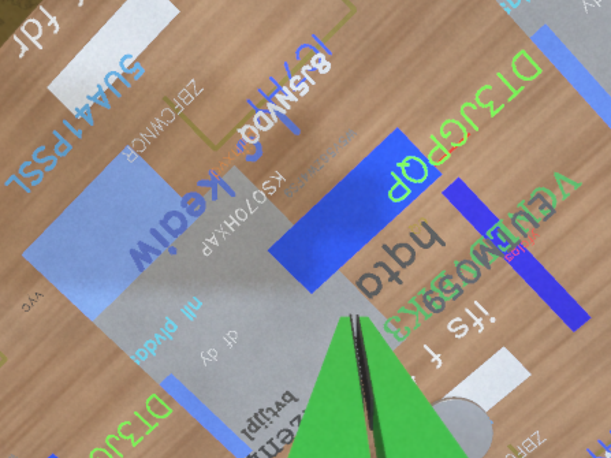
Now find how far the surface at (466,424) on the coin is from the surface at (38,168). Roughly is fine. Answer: 16 centimeters
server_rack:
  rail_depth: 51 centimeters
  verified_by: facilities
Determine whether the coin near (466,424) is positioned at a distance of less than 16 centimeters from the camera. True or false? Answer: false
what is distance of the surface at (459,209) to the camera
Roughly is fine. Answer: 21 centimeters
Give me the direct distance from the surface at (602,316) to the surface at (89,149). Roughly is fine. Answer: 17 centimeters
